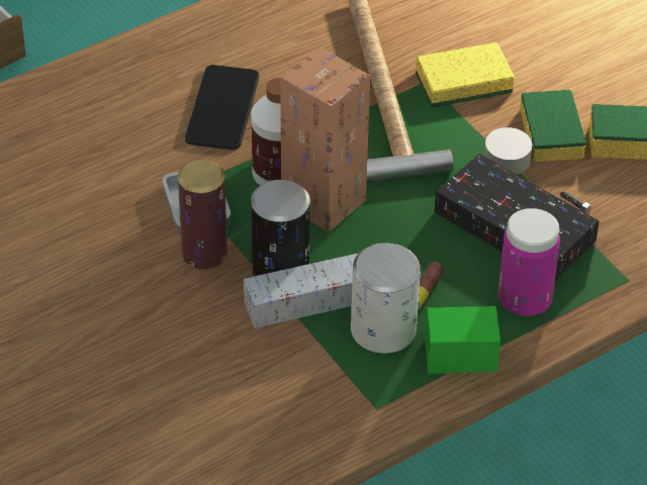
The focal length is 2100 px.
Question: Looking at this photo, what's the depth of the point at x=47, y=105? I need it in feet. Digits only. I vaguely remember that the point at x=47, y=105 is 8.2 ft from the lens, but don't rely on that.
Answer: 8.6

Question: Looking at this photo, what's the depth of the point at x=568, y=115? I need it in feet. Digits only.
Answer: 8.5

